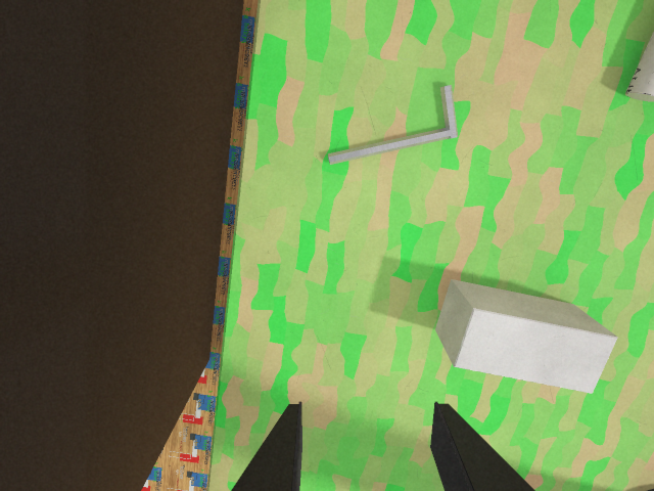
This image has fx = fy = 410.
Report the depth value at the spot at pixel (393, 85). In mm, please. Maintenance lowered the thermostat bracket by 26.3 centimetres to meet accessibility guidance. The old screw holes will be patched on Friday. 270 millimetres.
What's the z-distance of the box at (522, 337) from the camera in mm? 262 millimetres.
